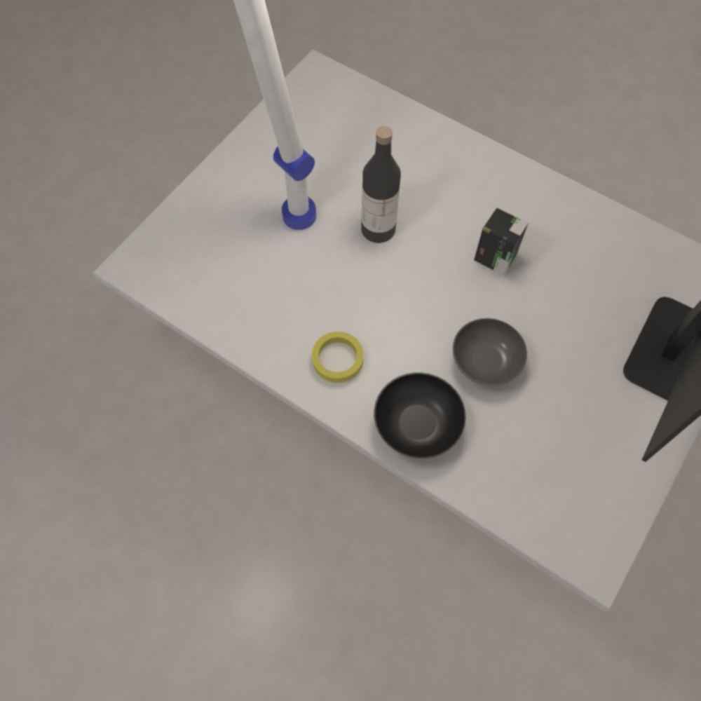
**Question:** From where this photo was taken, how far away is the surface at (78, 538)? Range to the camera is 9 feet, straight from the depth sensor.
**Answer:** 9 feet

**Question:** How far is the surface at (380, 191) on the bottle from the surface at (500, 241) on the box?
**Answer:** approx. 1.2 feet

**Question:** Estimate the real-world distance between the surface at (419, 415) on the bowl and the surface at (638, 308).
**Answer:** approx. 2.4 feet

